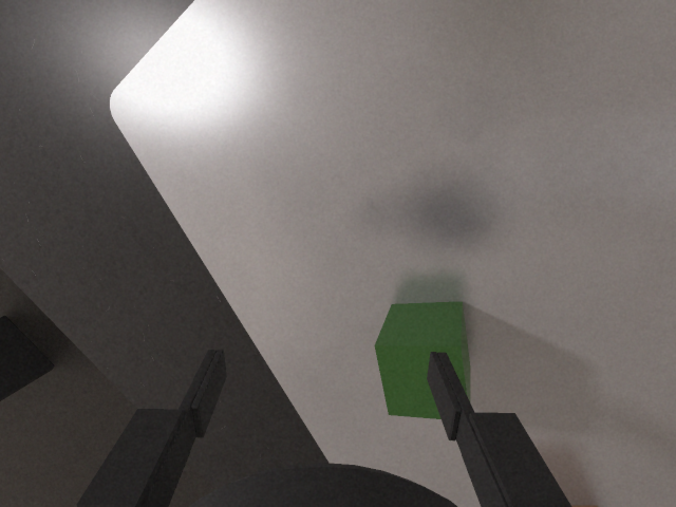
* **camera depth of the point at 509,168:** 19.2 cm
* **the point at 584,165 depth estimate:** 18.1 cm
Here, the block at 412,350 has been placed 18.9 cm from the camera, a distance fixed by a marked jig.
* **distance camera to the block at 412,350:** 18.9 cm
